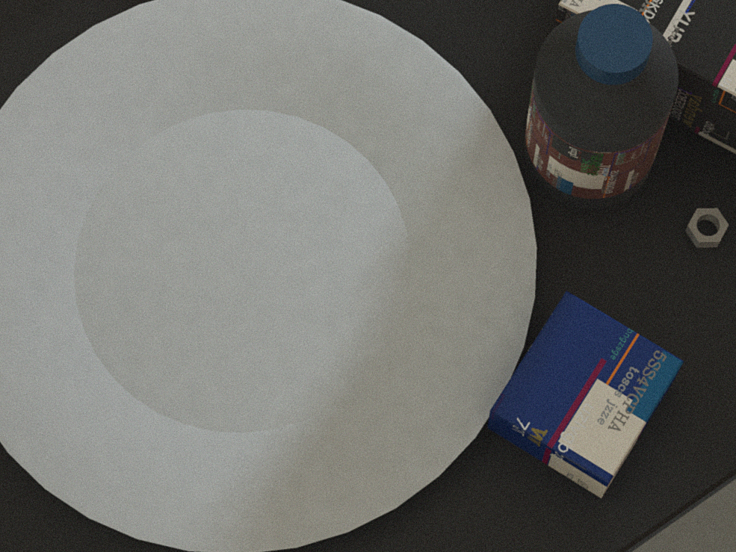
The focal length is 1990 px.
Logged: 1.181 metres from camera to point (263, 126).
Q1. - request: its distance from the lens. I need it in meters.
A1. 1.181 metres

